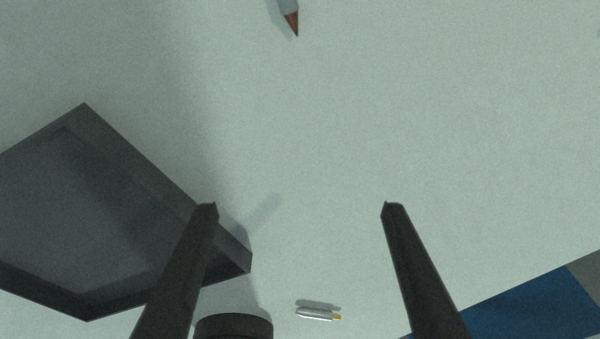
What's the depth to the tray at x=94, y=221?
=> 19.1 cm, roughly.
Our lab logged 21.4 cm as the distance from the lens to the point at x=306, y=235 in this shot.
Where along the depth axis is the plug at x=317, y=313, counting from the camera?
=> 29.1 cm.
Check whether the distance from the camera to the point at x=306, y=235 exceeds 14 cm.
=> yes
